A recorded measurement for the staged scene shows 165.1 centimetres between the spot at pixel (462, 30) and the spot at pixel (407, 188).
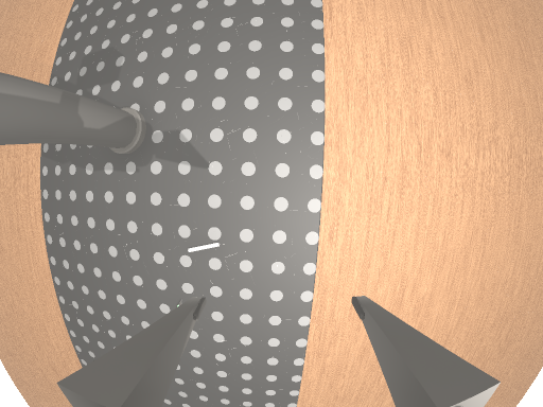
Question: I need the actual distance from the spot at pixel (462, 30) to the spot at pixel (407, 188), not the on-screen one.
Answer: 165.1 centimetres.

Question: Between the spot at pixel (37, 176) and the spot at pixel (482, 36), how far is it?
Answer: 441.6 centimetres.

